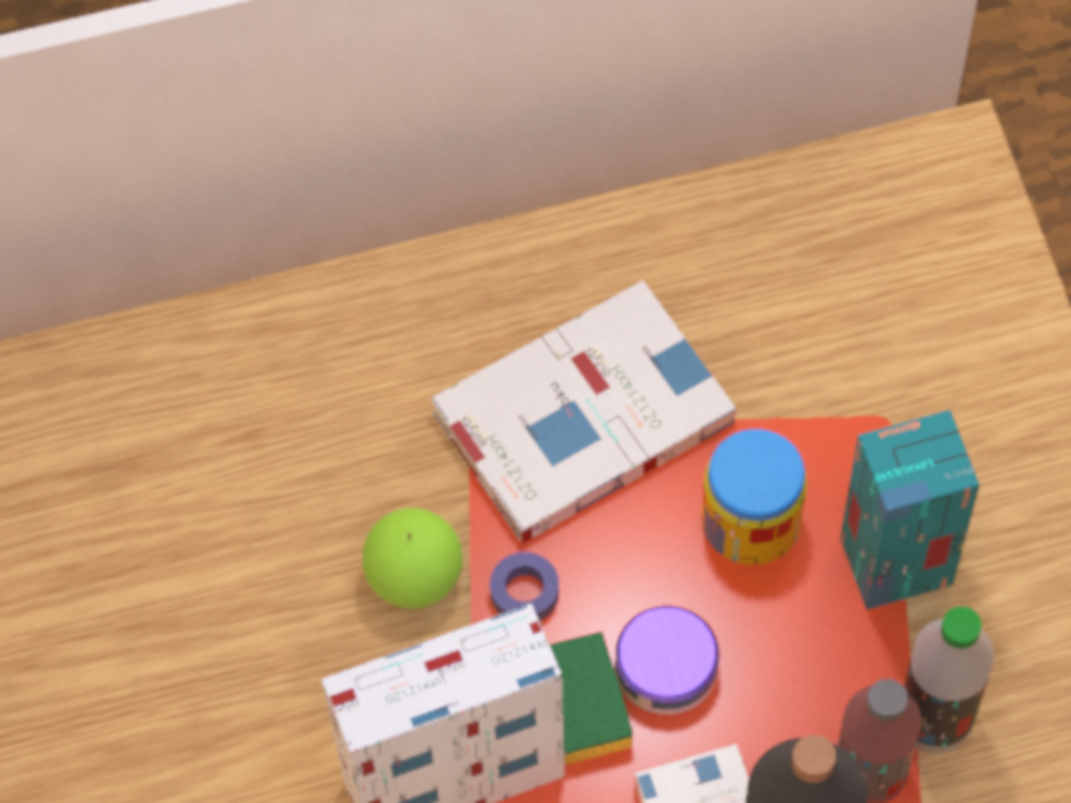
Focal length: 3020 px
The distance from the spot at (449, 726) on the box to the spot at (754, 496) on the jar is 35 centimeters.
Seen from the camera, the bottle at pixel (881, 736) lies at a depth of 232 centimeters.
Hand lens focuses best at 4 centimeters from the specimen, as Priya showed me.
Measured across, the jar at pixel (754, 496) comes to 8 centimeters.
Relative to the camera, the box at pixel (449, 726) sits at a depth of 225 centimeters.
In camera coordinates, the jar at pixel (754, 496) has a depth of 243 centimeters.
